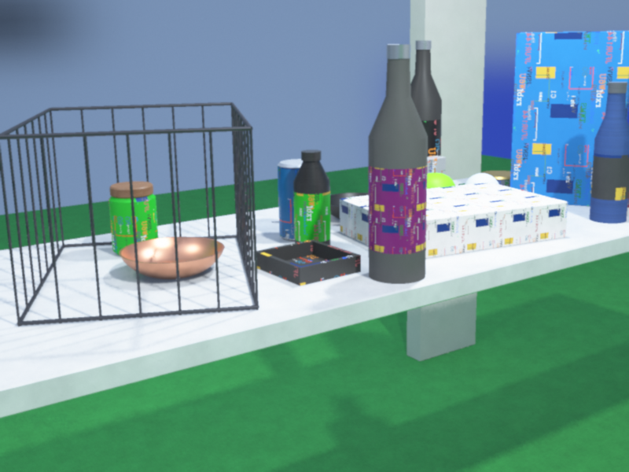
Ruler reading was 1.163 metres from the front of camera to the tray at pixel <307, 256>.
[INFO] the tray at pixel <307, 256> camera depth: 1.163 metres
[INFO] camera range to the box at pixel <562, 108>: 1.456 metres
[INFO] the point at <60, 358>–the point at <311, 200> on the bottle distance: 0.477 metres
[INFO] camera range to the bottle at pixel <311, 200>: 1.18 metres
